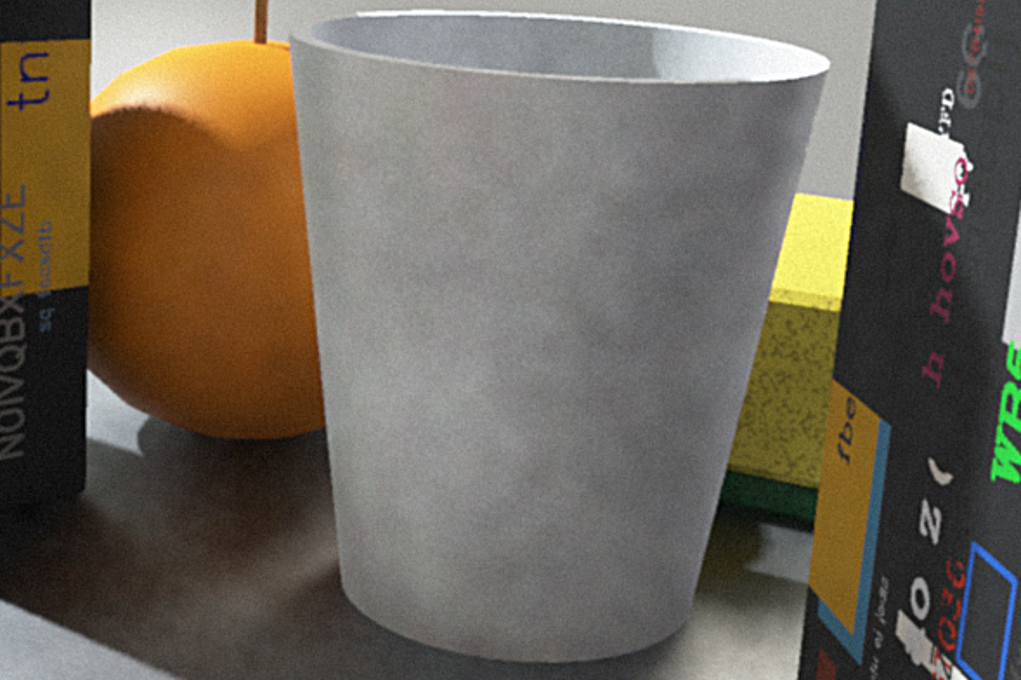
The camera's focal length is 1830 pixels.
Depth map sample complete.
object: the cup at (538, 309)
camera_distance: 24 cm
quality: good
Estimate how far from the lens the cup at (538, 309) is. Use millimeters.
240mm
